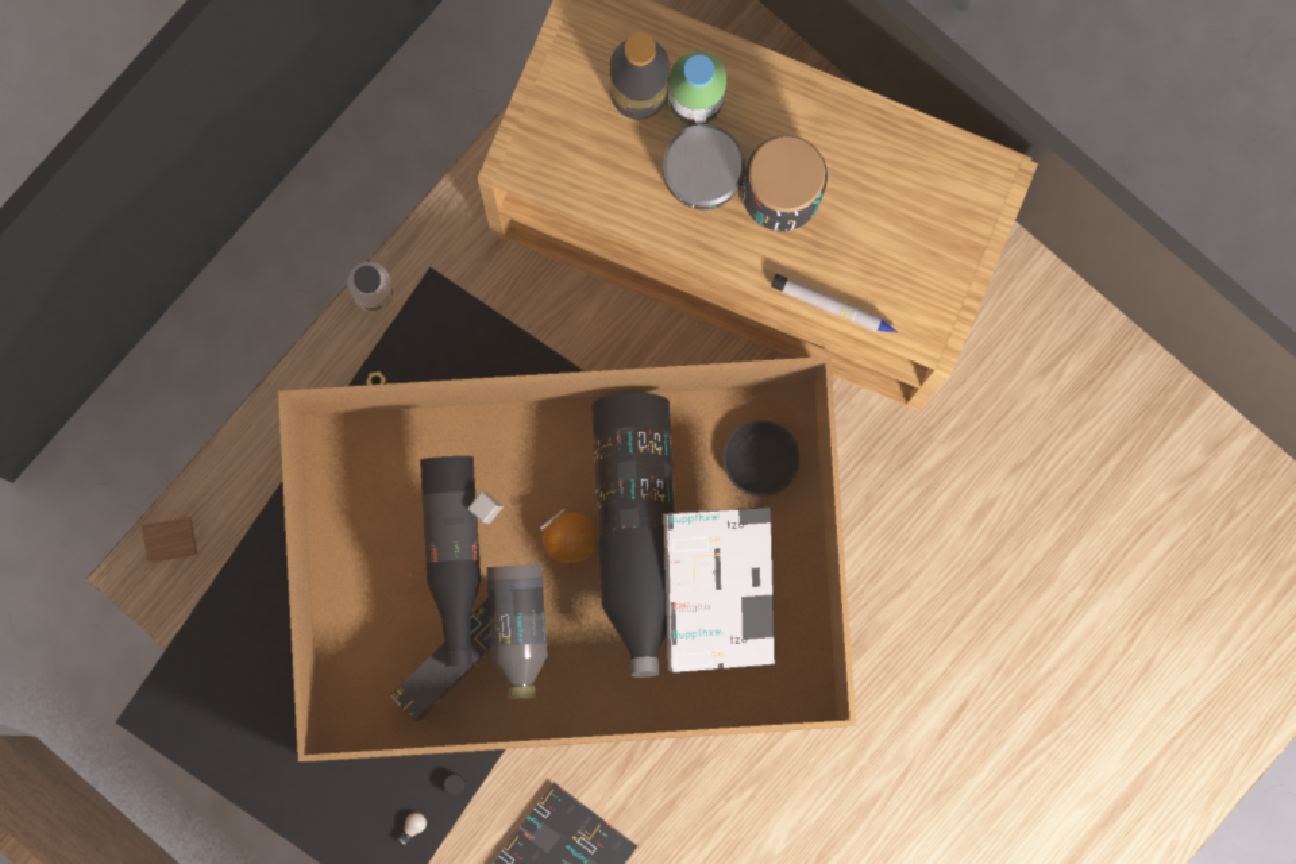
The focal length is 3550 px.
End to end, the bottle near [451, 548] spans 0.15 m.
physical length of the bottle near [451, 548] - 0.15 m
